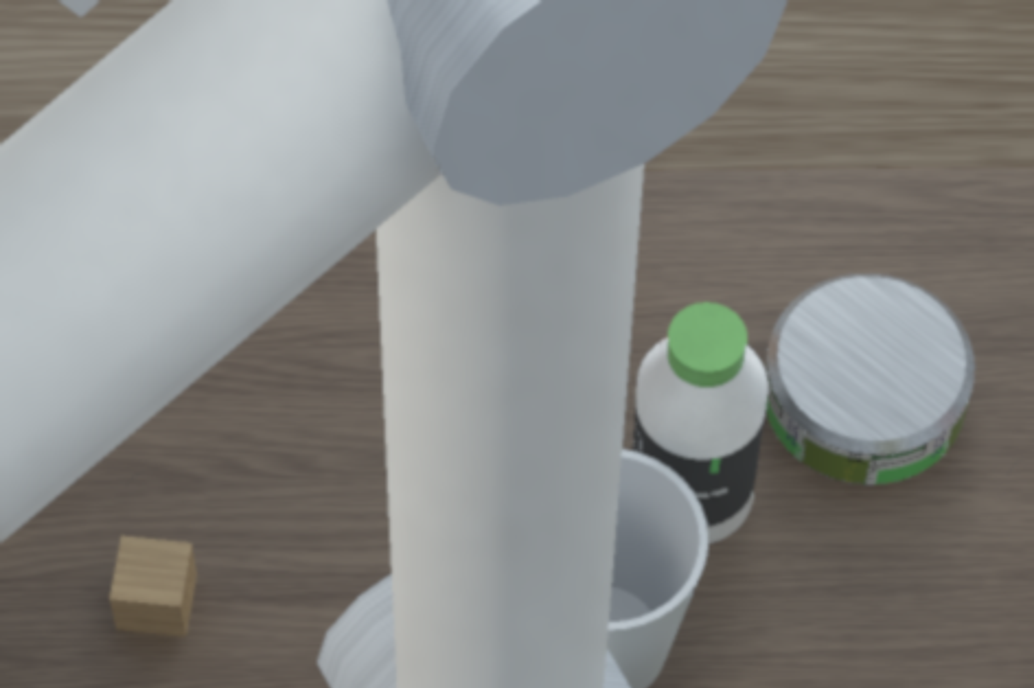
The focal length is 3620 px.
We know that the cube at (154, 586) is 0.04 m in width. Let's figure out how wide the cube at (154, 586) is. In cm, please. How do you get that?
True span = 4.0 cm (your figure)
So the width is 4.0 cm.
